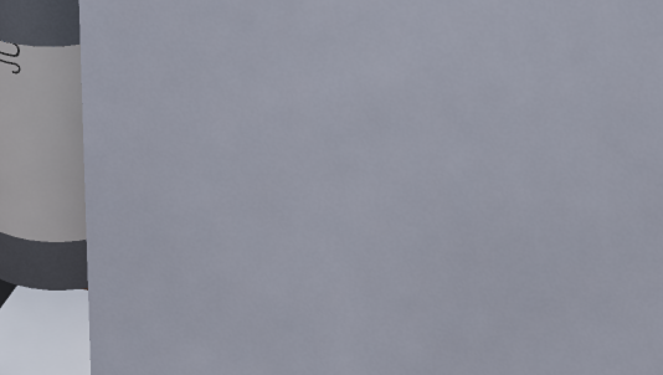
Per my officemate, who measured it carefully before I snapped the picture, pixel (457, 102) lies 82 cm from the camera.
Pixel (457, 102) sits 82 cm from the camera.
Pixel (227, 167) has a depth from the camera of 86 cm.
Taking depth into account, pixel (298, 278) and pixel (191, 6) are 8 cm apart.
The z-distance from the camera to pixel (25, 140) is 106 cm.
